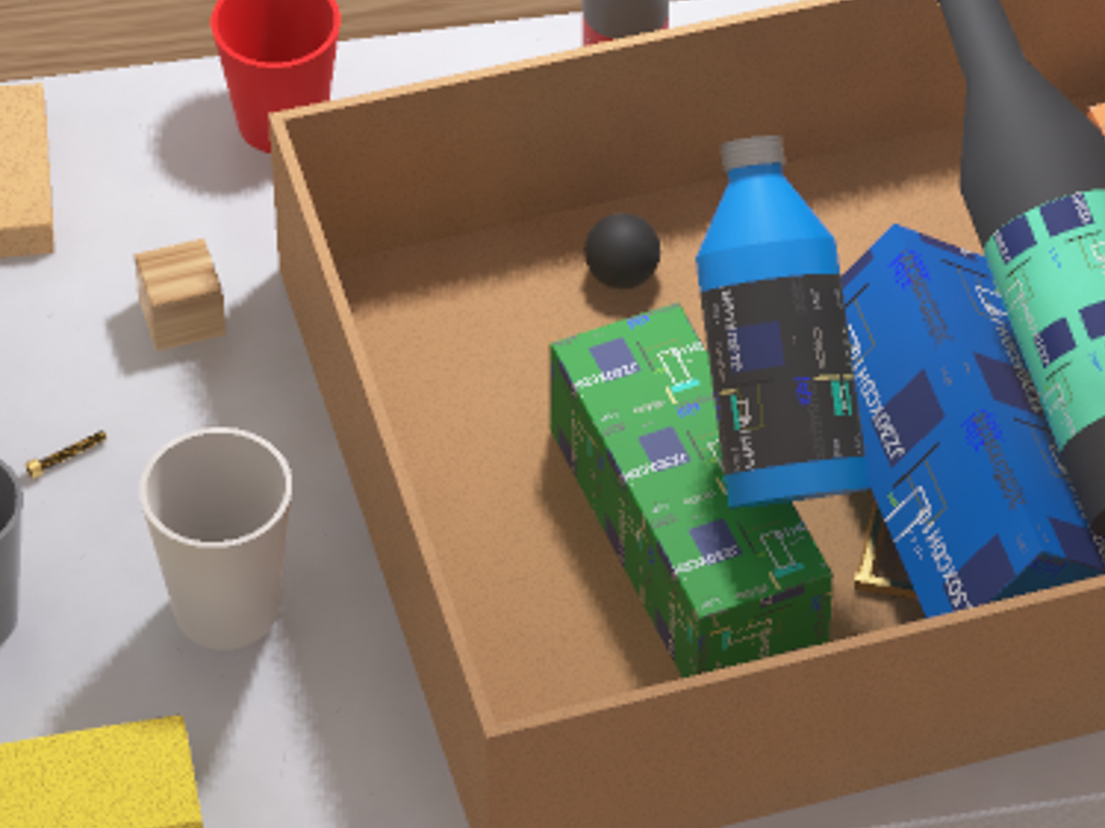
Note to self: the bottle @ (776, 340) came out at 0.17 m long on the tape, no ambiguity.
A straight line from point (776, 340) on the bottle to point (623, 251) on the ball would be 0.22 m long.
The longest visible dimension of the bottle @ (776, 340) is 0.17 m.
